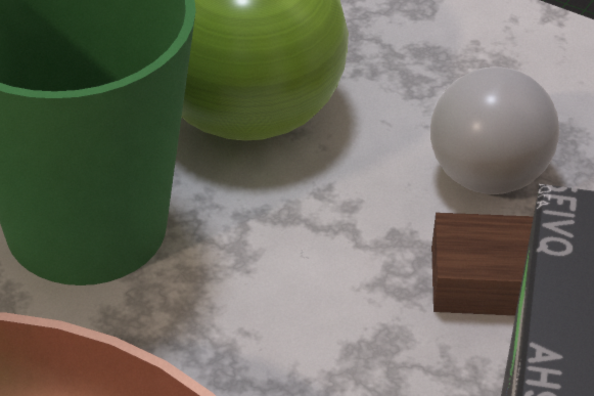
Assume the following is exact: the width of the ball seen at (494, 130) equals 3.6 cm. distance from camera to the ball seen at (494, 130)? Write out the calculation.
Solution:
True span = 3.6 cm, as given
Edge pixels: (430, 130), (558, 130)
Span in pixels = 558 − 430 = 128 px
Focal length ≈ 1630 px
Depth = focal length × true span / span in pixels = 1630 × 3.6 / 128 = 45.8 cm
